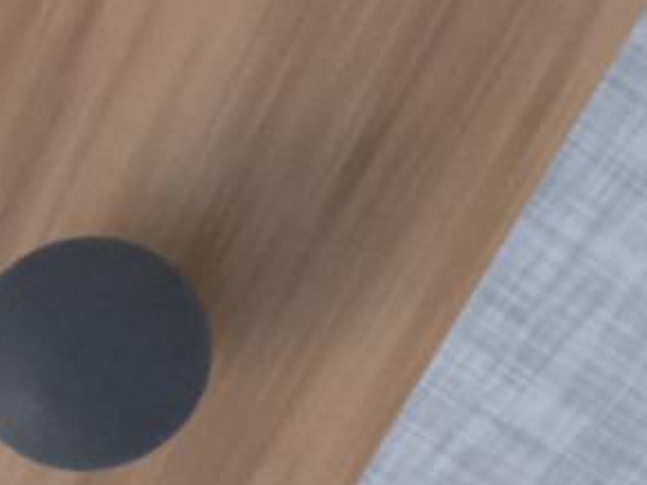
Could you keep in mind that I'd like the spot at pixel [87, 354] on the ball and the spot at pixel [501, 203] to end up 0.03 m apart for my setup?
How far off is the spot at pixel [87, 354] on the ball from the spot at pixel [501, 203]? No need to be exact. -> 0.08 m
